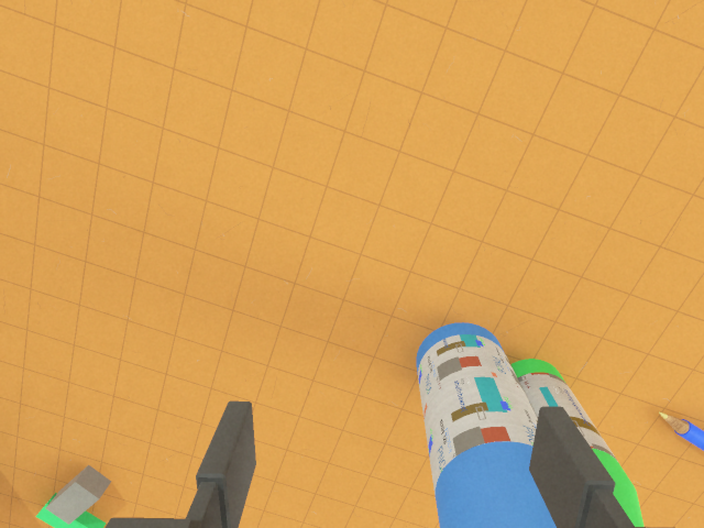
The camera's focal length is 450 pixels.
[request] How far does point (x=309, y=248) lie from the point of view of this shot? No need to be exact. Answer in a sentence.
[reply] I'd say 0.27 m.
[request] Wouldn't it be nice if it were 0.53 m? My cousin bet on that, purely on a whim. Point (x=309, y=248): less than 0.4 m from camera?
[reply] yes
